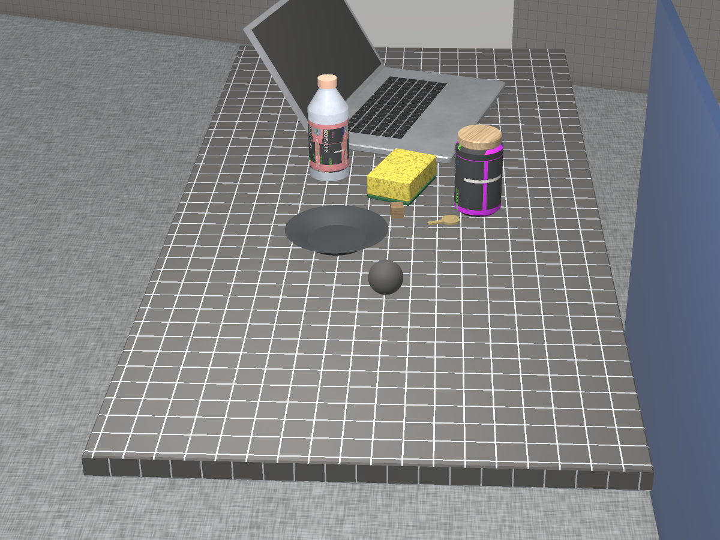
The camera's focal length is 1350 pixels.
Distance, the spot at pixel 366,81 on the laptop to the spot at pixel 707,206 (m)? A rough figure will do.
0.7

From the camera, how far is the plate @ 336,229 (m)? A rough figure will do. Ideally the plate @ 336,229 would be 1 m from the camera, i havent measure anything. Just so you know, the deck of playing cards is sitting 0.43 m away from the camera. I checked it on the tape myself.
2

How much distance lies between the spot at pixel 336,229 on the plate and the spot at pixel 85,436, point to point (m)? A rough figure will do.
1

